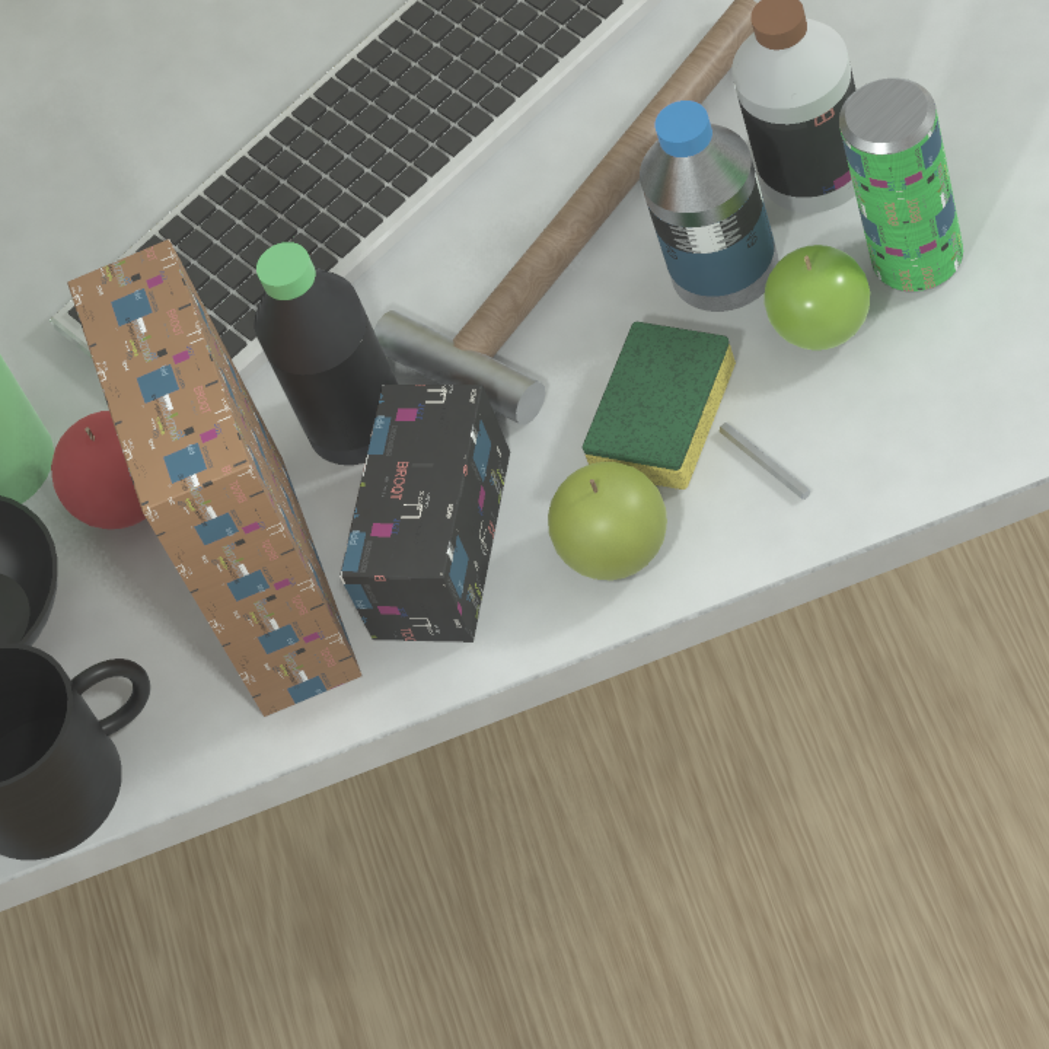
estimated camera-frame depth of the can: 5.9 feet
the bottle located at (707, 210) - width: 0.2 feet
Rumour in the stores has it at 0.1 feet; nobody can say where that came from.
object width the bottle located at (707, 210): 0.2 feet
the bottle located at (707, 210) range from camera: 6 feet
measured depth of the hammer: 6.4 feet
